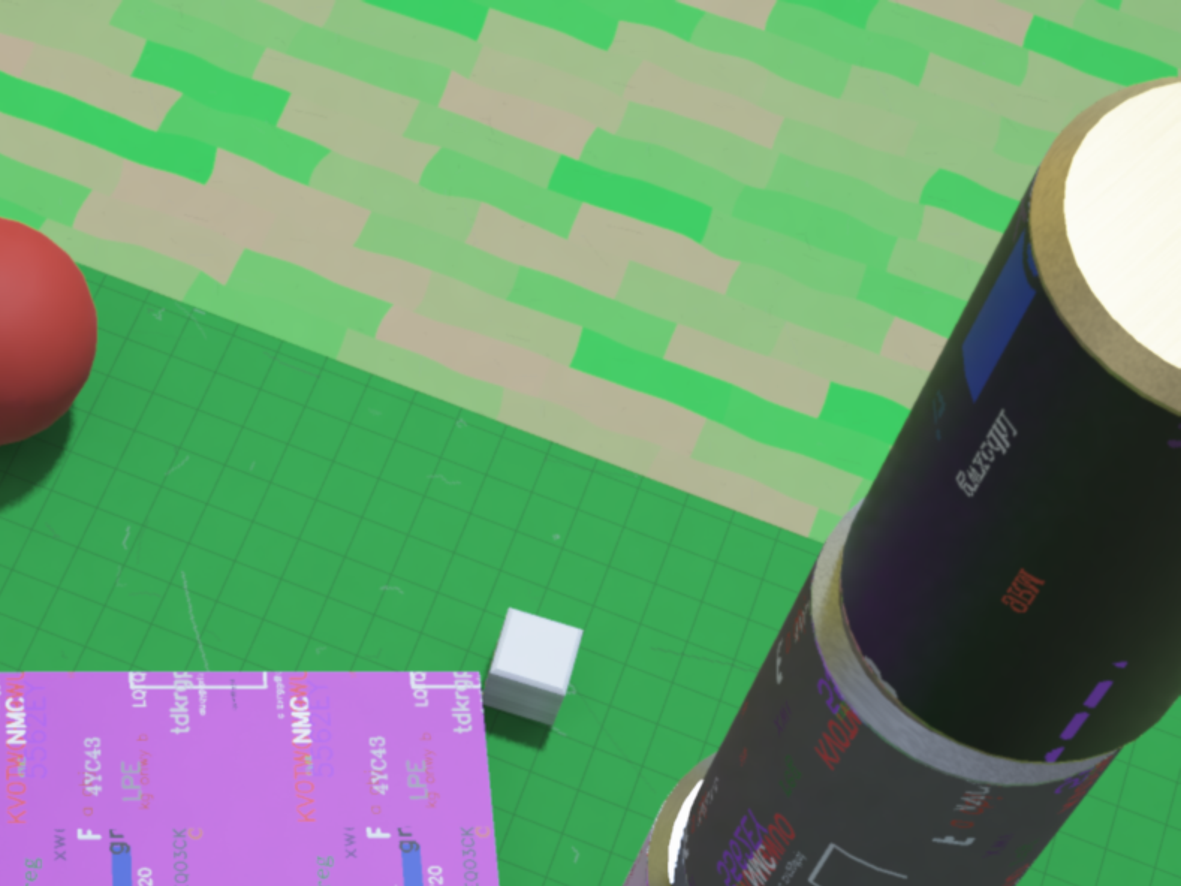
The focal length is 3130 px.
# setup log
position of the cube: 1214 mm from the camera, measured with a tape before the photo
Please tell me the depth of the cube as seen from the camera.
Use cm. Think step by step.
Depth ≈ 121.4 cm (as stated)
So the depth is 121.4 cm.
